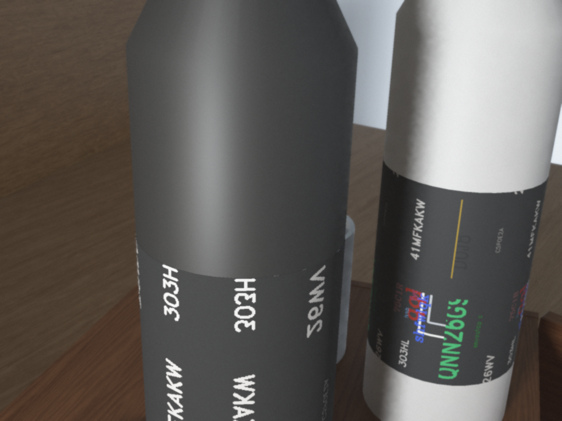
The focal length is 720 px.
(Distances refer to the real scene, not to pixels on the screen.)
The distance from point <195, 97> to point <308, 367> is 12.1 centimeters.
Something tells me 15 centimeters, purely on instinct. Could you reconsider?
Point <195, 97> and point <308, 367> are 12.1 centimeters apart.
